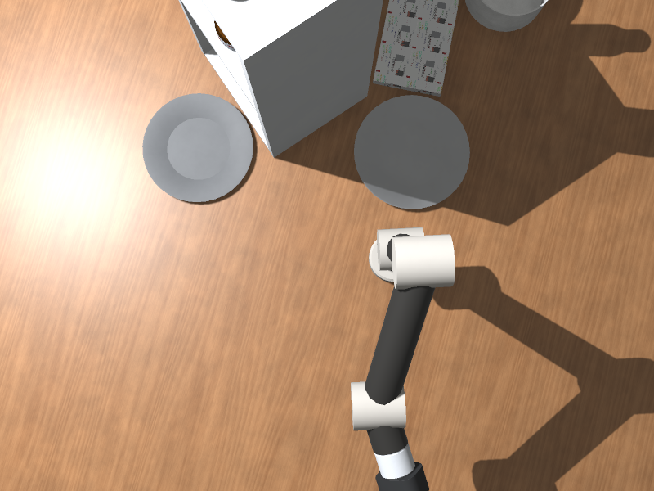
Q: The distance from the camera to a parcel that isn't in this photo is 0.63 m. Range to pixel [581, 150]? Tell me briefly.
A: The distance from the camera to pixel [581, 150] is 1.7 m.
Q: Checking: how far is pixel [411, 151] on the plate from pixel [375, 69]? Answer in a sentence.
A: In the real scene, pixel [411, 151] on the plate and pixel [375, 69] are separated by 0.18 m, point to point.
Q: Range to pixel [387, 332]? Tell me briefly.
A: The camera is separated from pixel [387, 332] by 1.2 m.
